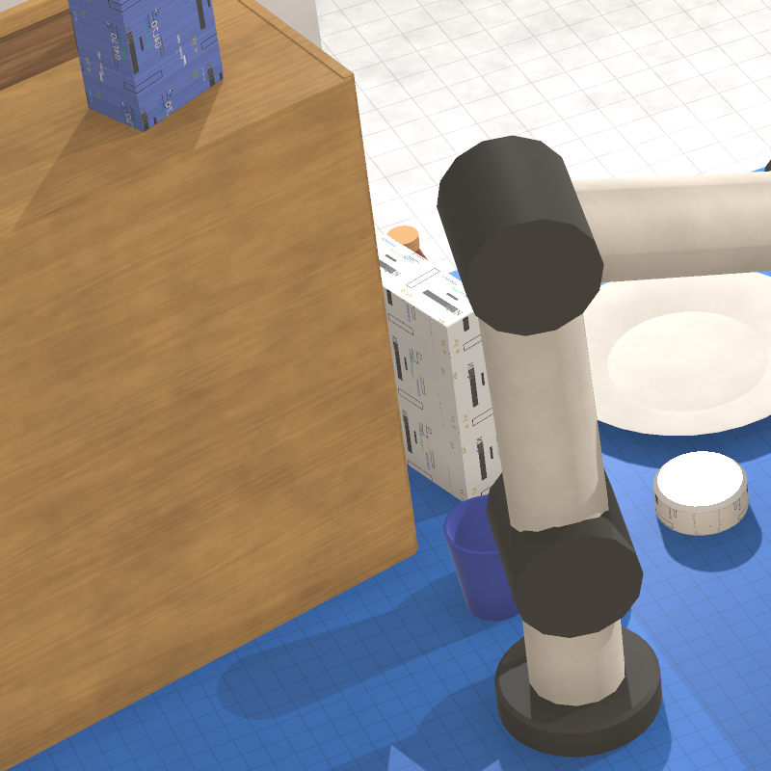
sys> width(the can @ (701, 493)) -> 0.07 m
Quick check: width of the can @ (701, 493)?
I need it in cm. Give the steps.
Actual span ≈ 7.0 cm (your figure)
There's nothing to calculate: the width is 7.0 cm.
